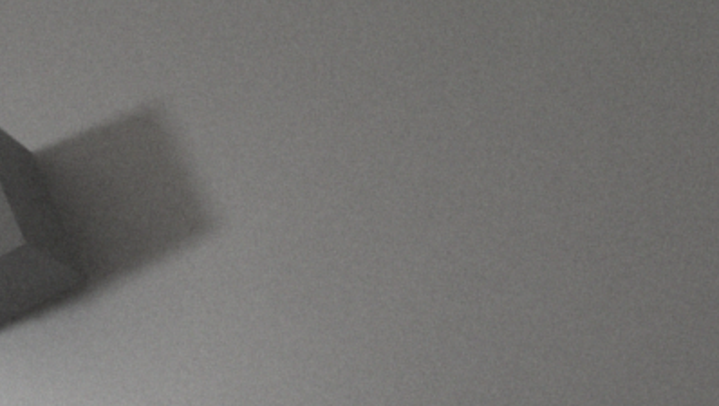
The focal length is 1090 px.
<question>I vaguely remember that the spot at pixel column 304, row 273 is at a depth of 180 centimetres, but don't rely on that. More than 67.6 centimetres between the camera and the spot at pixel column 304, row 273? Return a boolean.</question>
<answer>False</answer>
